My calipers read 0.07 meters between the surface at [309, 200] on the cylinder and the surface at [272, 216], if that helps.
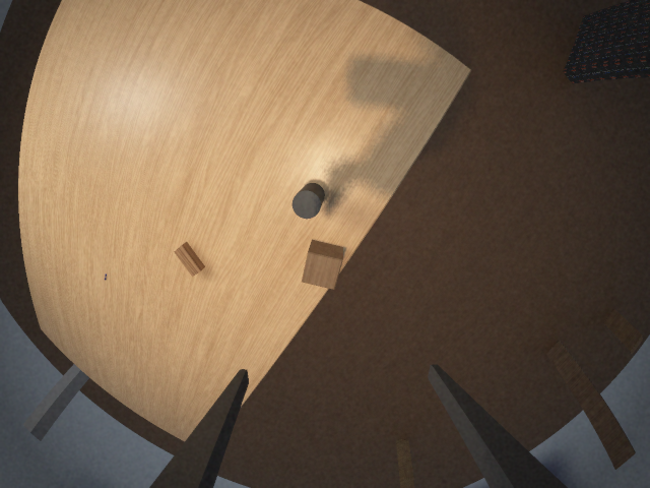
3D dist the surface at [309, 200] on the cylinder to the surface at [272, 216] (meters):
0.07
